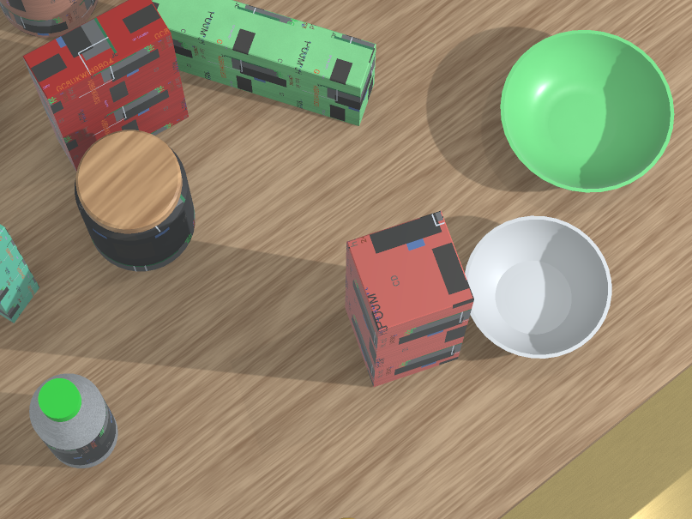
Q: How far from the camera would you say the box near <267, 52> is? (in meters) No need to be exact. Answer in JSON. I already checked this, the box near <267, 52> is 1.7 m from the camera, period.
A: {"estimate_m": 1.7}
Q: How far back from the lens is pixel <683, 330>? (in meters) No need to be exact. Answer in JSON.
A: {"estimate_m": 1.7}
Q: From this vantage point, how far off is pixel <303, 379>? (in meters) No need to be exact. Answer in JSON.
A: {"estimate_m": 1.7}
